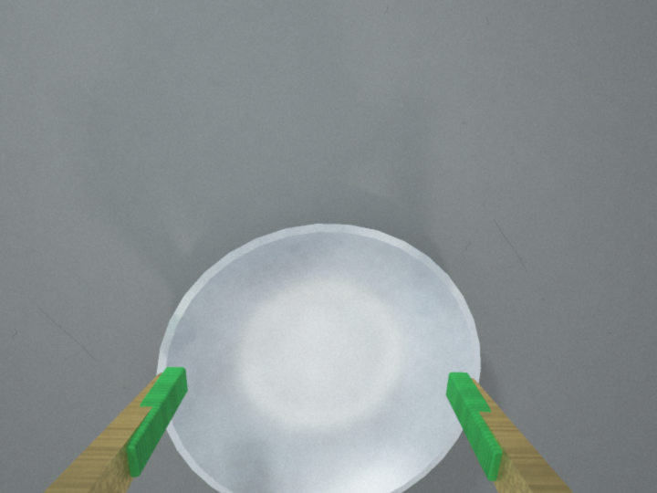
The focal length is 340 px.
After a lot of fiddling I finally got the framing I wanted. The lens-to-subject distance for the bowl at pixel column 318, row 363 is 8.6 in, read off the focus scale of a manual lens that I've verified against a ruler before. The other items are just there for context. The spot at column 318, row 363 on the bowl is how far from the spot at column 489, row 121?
~7.3 in
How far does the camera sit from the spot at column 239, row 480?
~7.9 in
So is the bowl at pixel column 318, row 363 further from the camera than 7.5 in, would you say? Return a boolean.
True
